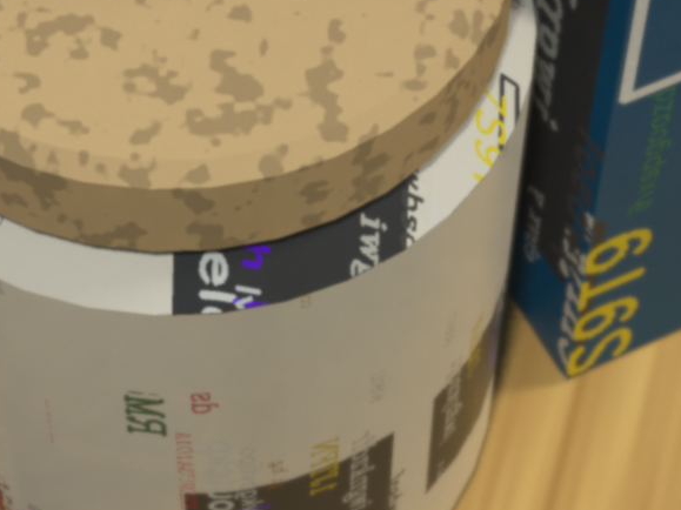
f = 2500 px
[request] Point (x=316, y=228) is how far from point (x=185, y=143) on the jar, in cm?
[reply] 2 centimeters
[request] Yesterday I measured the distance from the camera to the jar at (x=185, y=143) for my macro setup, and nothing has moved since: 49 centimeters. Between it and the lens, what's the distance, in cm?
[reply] 49 centimeters
